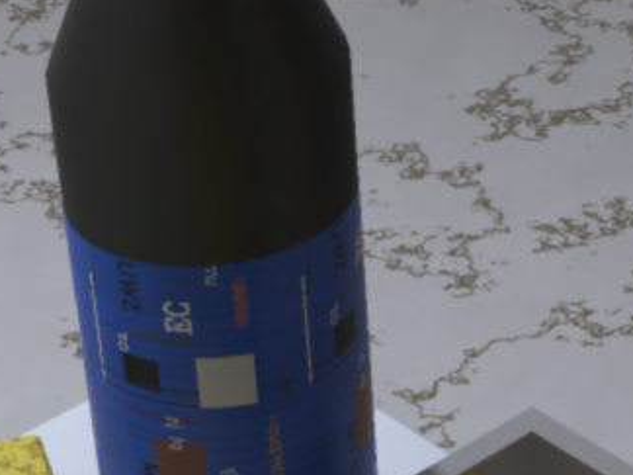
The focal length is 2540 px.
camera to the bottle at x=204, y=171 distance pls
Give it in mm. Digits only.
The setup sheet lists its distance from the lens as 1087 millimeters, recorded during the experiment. 1087
